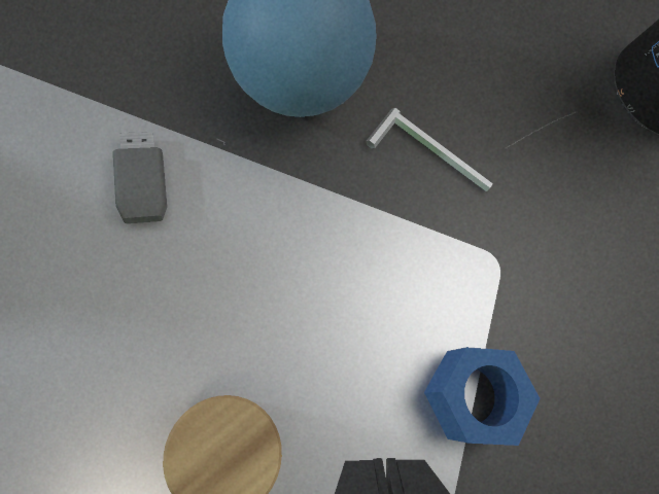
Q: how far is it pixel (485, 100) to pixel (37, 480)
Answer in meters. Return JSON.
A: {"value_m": 0.273}
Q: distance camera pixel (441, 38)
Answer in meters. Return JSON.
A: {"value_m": 0.292}
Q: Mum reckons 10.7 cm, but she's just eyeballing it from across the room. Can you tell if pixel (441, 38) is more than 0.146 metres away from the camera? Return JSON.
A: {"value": true}
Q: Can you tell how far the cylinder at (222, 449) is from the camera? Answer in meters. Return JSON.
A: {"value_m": 0.178}
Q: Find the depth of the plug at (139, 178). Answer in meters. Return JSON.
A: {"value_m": 0.223}
